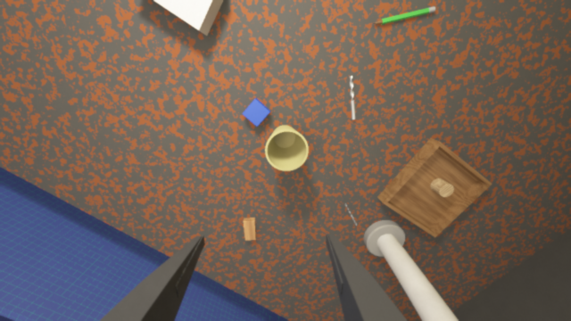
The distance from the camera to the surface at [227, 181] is 45.3 cm.
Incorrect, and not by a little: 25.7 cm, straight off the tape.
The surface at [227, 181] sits 25.7 cm from the camera.
